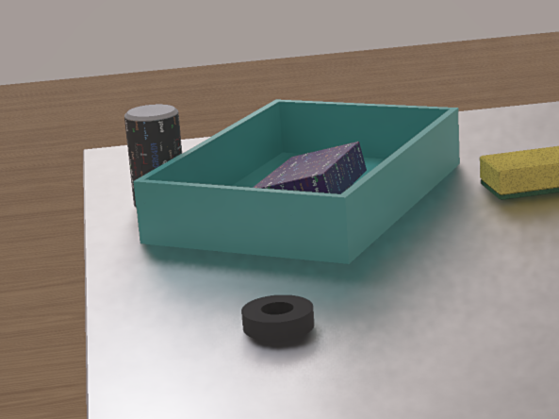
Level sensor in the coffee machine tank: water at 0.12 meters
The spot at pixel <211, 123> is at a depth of 5.36 meters.
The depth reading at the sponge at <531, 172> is 1.67 meters.
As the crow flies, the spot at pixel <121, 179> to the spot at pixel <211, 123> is 3.52 meters.
